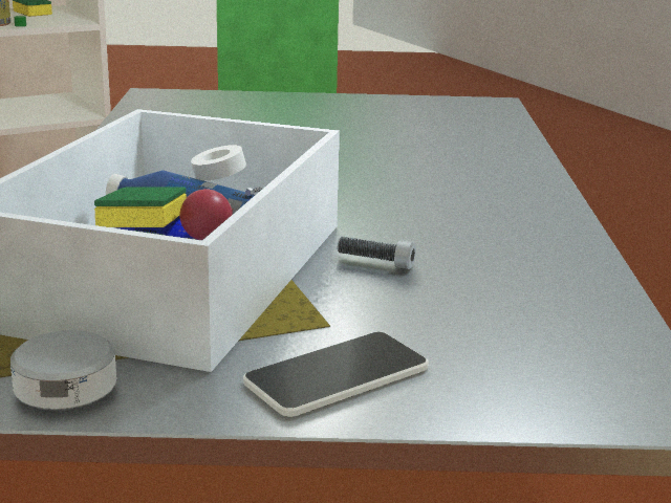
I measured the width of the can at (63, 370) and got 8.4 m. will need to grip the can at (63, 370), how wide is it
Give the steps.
8.4 m can't be right, so I'll go by the picture.
Distance from the camera ≈ 83.9 cm
Endpoints: (11, 370), (115, 370)
Span in pixels = 115 - 11 = 104 px
Focal length ≈ 1020 px
Actual span = distance from the camera × span in pixels / focal length = 83.9 × 104 / 1020 = 8.6 cm
